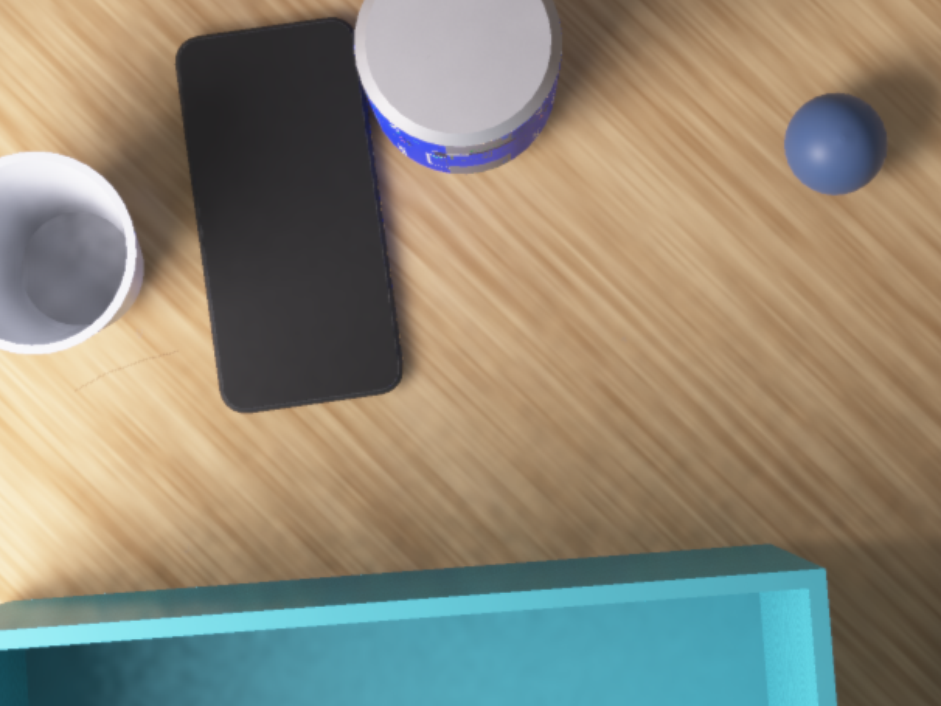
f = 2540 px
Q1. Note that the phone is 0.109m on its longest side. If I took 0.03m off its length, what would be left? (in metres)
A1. 0.079m

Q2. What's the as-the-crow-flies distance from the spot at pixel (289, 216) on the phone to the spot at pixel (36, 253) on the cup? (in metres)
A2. 0.074m

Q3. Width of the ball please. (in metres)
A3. 0.028m

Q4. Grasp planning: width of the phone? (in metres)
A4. 0.052m

